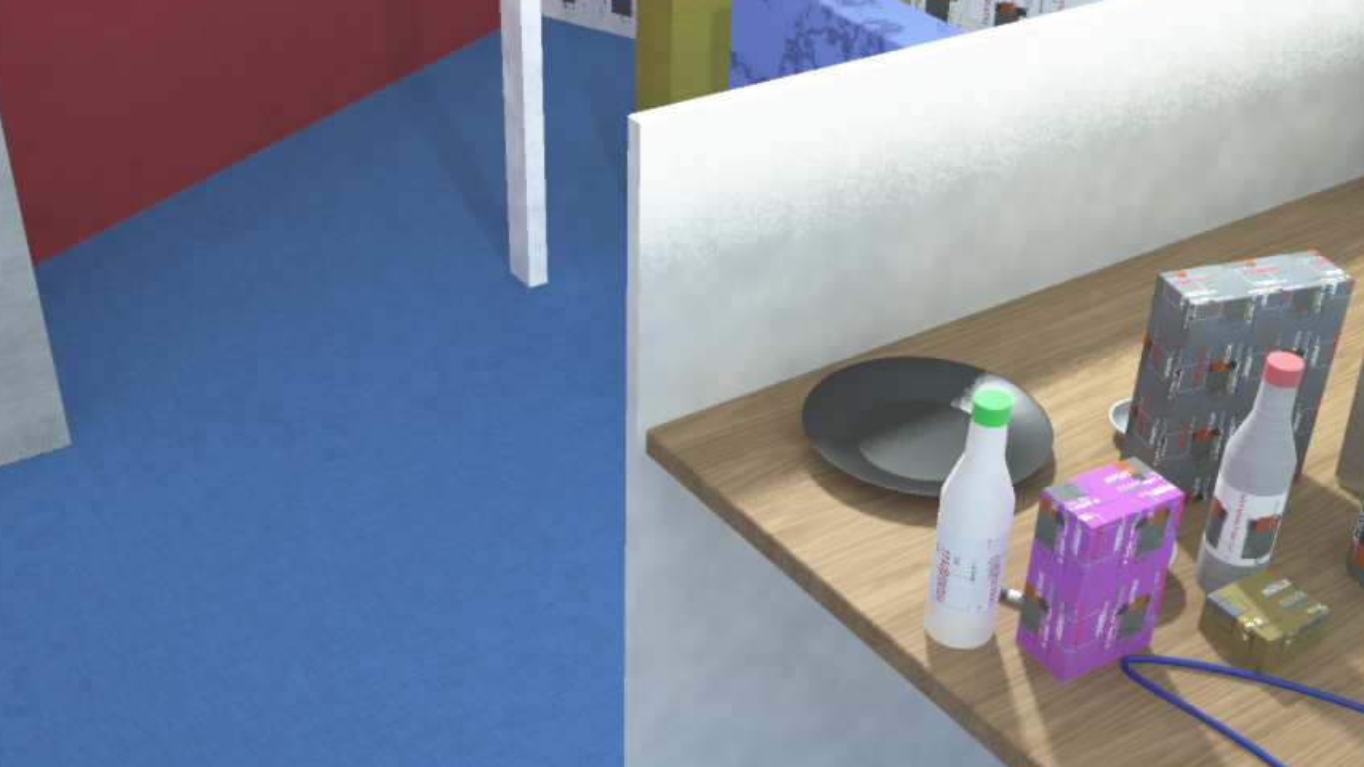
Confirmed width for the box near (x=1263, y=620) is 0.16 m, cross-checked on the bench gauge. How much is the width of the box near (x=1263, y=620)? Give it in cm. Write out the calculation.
Physical size = 16.0 cm (from the question)
There's nothing to calculate: the width is 16.0 cm.
